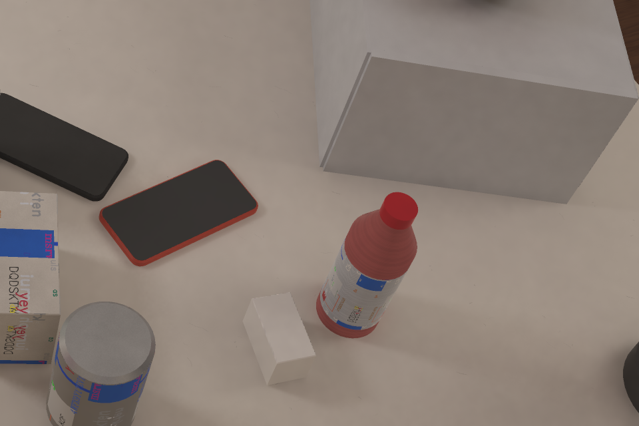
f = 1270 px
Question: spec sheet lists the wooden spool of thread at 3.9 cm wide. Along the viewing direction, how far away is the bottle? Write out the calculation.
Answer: True size ≈ 6.1 cm
Endpoints: (340, 248), (402, 279)
Apparent size = sqrt((402 - 340)^2 + (279 - 248)^2) = 69 px
Distance = focal length * true size / apparent size = 1270 * 6.1 / 69 = 112.3 cm
